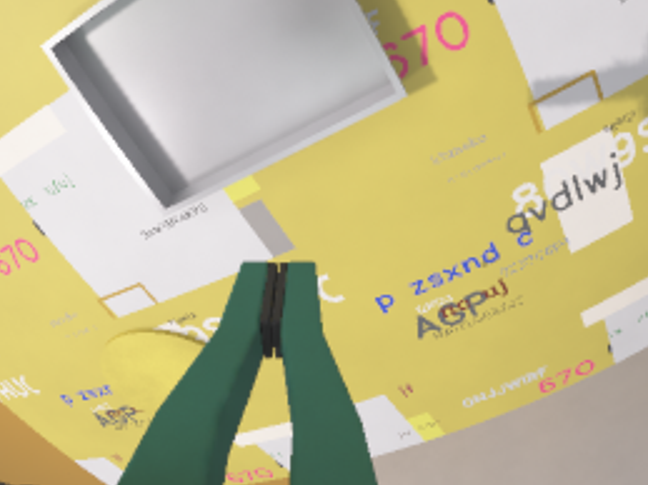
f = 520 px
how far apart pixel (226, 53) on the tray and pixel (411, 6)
About 8 centimetres.
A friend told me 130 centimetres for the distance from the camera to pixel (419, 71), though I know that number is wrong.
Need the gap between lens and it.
About 22 centimetres.
